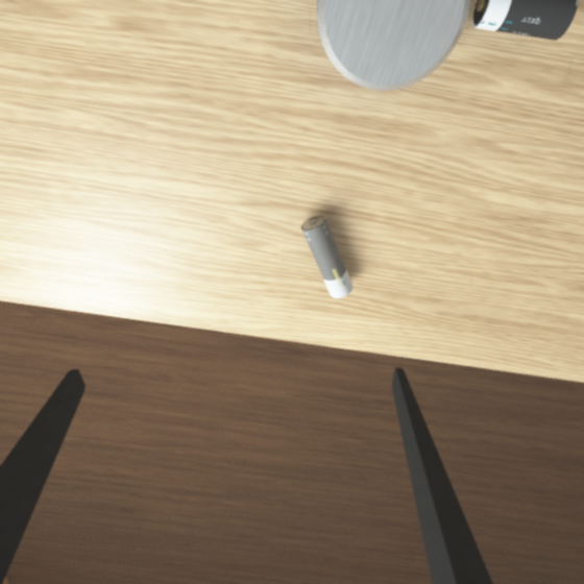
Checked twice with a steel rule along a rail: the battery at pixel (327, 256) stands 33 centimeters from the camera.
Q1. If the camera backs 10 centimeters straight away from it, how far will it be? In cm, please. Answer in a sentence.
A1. It works out to 43 centimeters.

